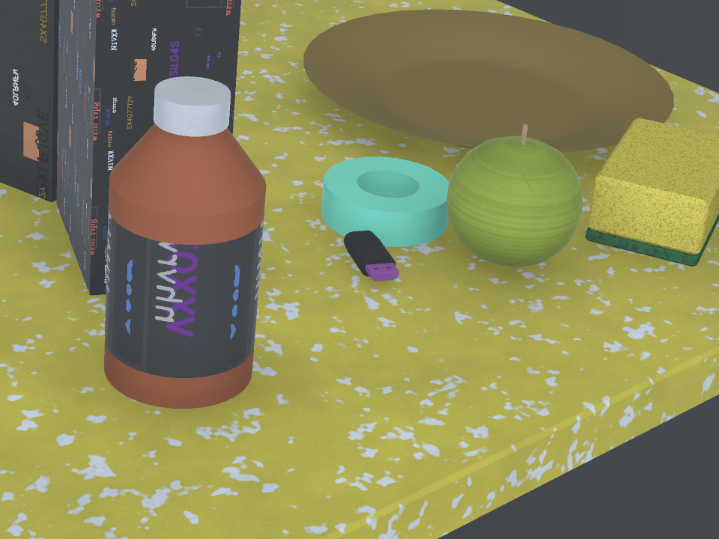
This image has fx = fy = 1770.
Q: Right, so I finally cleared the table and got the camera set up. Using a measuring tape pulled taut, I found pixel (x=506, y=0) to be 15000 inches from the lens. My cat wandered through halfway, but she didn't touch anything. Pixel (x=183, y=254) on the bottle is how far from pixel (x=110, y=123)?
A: Approximately 3.9 inches
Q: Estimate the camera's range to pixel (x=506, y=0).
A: I think there's been a mix-up: it looks like 60.9 inches, not 15000 inches.
